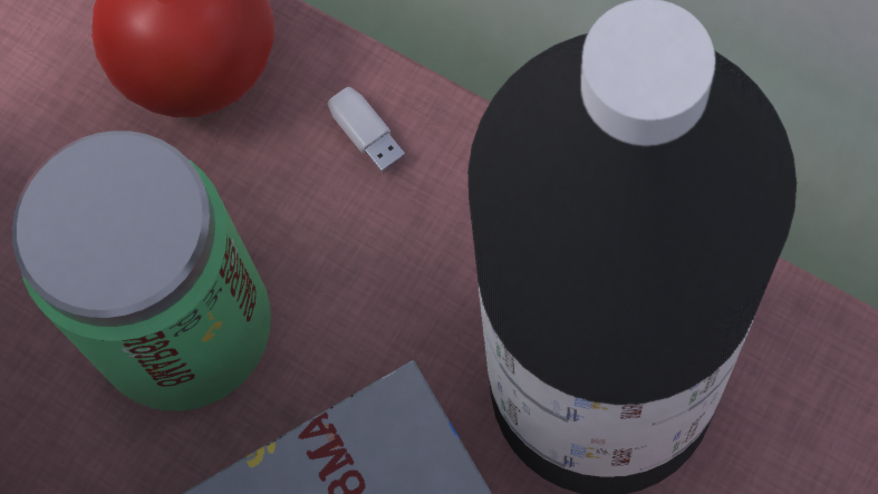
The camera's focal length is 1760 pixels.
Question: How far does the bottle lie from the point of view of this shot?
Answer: roughly 433 millimeters

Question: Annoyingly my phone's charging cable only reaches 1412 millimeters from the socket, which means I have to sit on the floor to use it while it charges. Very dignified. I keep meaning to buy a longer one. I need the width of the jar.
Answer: roughly 67 millimeters

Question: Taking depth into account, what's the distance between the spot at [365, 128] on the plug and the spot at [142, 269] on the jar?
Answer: roughly 166 millimeters

